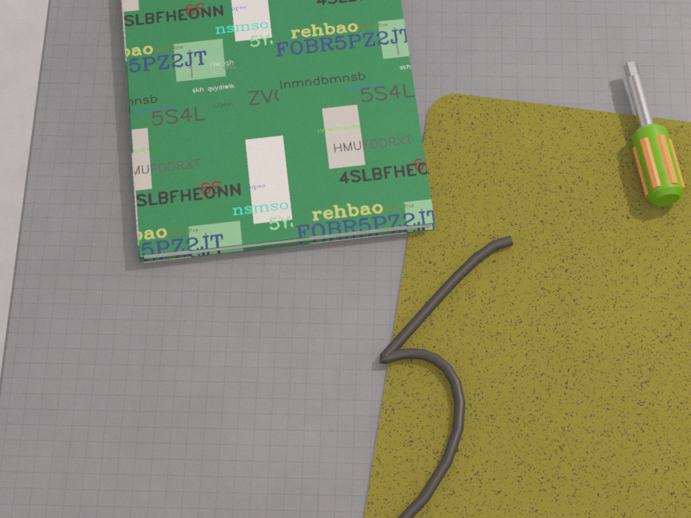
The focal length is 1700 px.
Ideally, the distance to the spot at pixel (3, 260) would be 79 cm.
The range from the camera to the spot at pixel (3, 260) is 192 cm.
